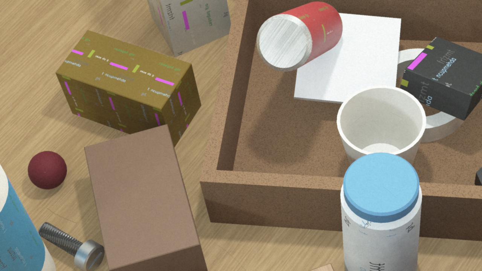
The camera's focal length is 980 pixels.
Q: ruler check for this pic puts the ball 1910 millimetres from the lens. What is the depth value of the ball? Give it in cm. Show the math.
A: Distance from the camera = 191.0 cm (your figure)
There's nothing to calculate: the depth is 191.0 cm.
